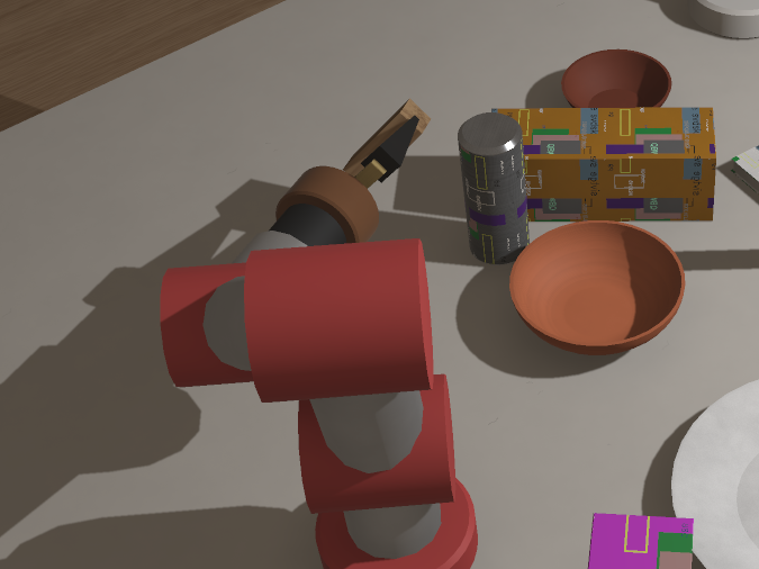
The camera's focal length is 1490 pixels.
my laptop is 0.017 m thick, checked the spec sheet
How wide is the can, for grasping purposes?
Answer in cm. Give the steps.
Depth ≈ 124.3 cm
Opposite edges: (463, 191), (525, 186)
Apparent size = √((525 − 463)² + (191 − 186)²) = 62 px
Real size = depth × apparent size / focal length = 124.3 × 62 / 1490 = 5.2 cm
